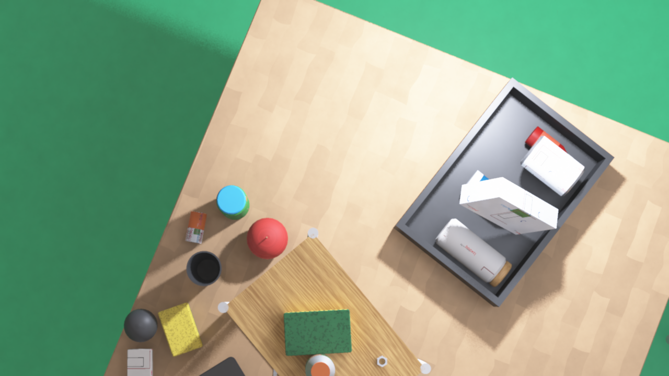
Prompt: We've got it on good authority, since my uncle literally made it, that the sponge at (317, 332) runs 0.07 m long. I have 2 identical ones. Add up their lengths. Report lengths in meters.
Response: 0.14 m.

